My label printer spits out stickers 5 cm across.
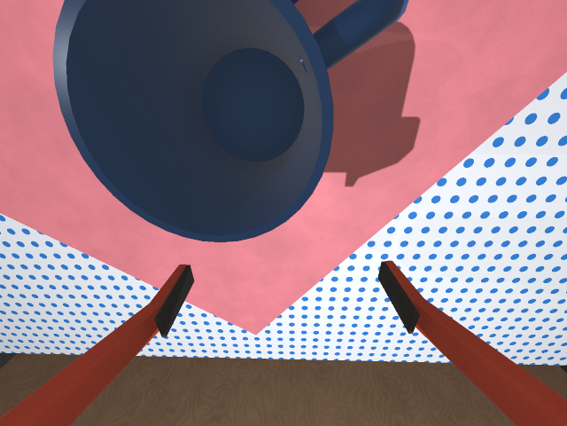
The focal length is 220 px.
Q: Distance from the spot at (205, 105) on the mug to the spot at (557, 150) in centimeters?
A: 25
